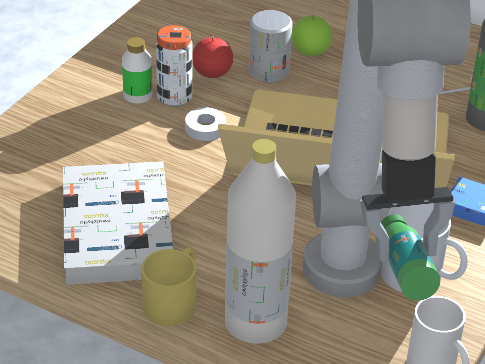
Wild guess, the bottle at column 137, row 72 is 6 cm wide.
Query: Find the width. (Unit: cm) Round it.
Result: 5
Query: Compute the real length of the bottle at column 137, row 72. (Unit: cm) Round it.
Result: 12
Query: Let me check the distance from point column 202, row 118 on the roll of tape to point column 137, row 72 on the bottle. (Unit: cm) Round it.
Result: 14
